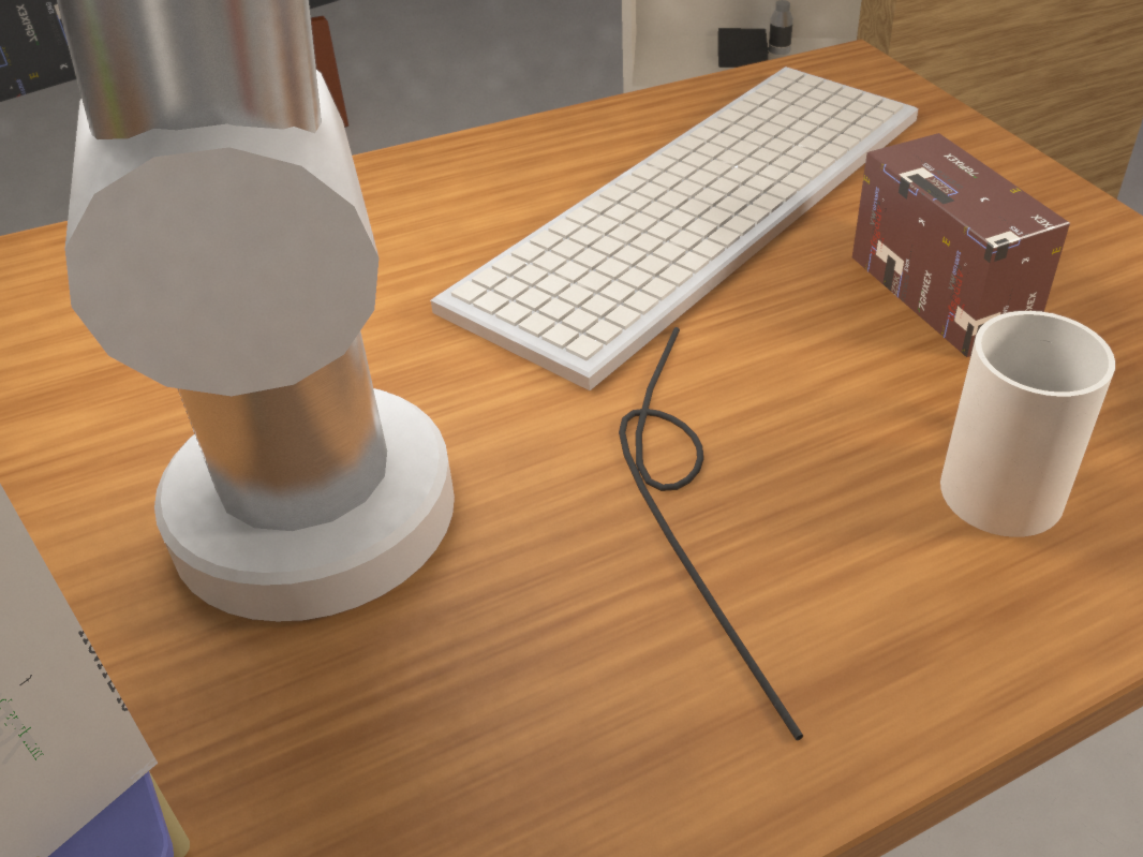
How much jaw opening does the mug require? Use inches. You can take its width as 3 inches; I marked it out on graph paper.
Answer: 3 inches
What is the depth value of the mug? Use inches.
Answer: about 24.9 inches
